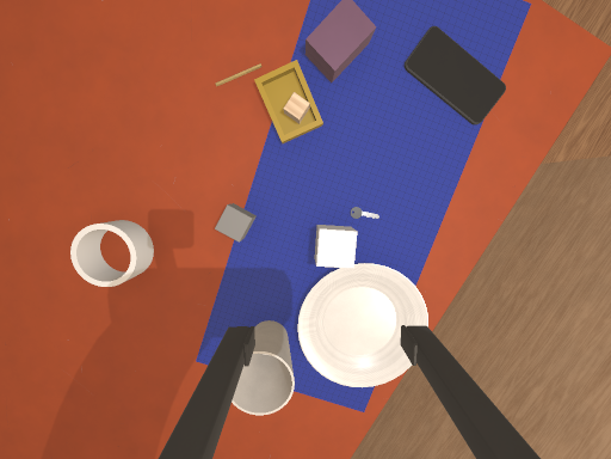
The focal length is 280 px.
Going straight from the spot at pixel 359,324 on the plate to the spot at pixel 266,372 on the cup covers 16.5 cm.
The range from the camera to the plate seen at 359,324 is 46.6 cm.
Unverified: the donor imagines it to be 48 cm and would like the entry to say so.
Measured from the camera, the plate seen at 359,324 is 46.6 cm away.
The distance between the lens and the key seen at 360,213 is 44.2 cm.
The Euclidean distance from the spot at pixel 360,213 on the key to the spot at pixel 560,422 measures 51.5 cm.
